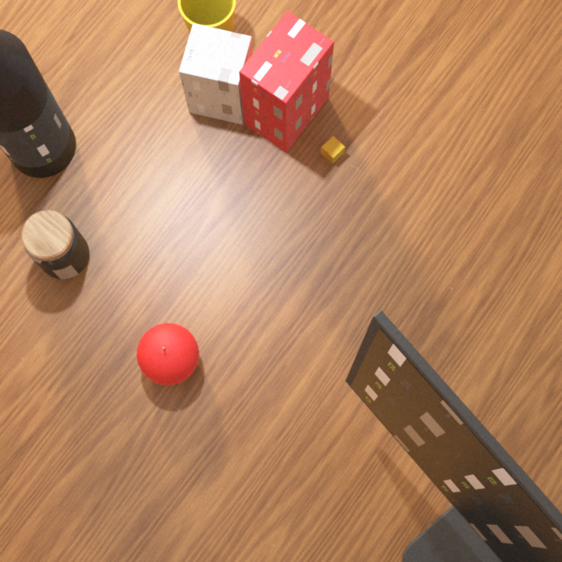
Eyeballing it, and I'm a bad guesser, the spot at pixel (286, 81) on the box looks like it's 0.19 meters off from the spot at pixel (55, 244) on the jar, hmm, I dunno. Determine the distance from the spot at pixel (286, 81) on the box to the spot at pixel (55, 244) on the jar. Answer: 0.327 meters
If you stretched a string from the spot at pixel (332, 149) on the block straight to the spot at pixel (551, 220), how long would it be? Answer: 0.291 meters
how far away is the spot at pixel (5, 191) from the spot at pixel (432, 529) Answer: 0.677 meters
